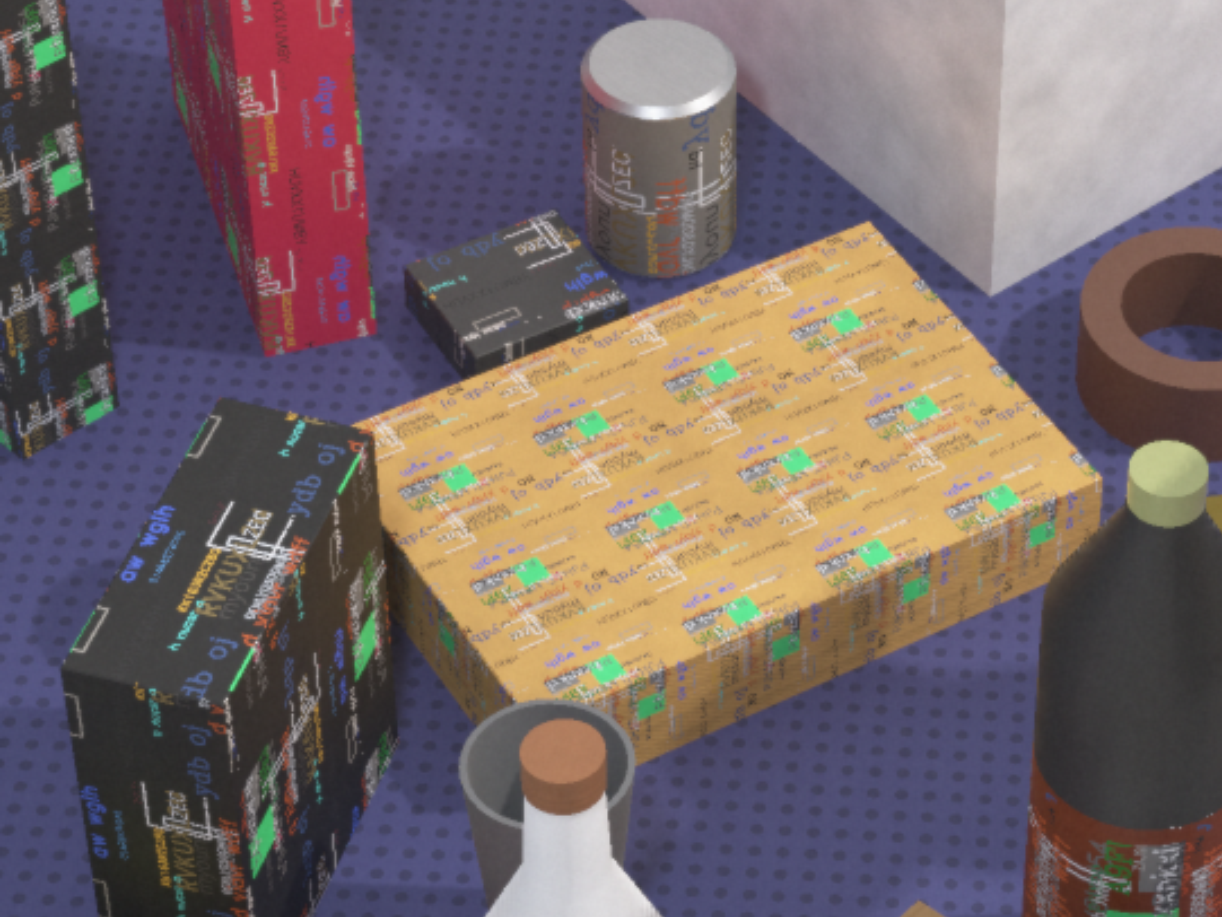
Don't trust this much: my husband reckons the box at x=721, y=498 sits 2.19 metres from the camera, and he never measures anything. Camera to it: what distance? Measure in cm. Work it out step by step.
Real span ≈ 30.1 cm
Opposite edges: (405, 630), (1019, 388)
Apparent span = √((1019 − 405)² + (630 − 388)²) = 660 px
Focal length ≈ 4460 px
Depth = focal length × real span / apparent span = 4460 × 30.1 / 660 = 203.4 cm
